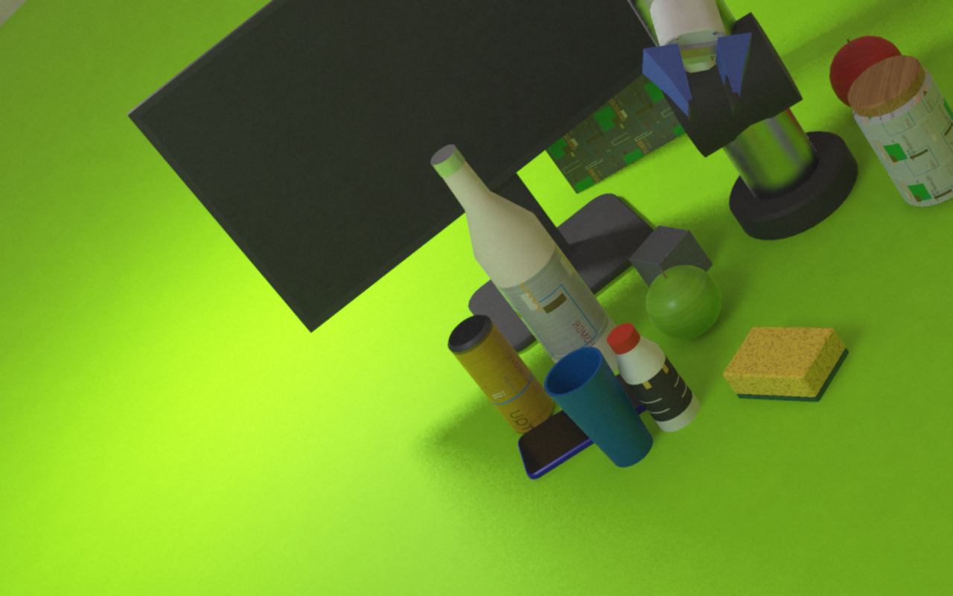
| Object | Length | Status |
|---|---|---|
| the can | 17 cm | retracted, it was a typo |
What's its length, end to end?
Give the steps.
Depth ≈ 206.8 cm
Edge pixels: (460, 323), (540, 422)
Apparent span = √((540 − 460)² + (422 − 323)²) = 127 px
Focal length ≈ 1980 px
True span = depth × apparent span / focal length = 206.8 × 127 / 1980 = 13.3 cm
